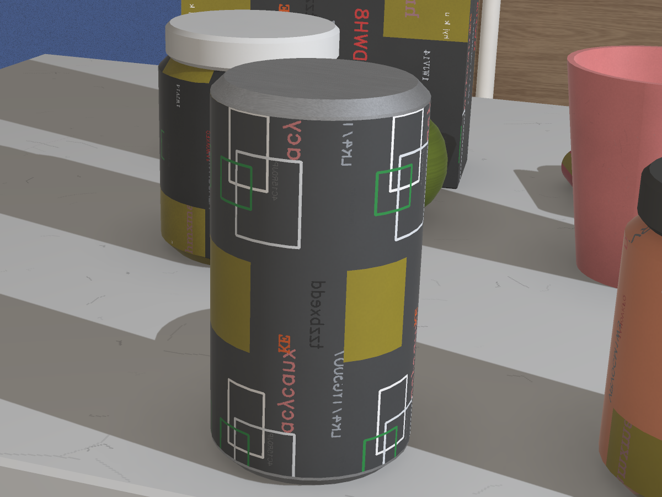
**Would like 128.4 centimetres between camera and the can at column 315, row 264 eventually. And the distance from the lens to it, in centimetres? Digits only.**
34.7

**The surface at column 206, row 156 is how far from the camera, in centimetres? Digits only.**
52.7

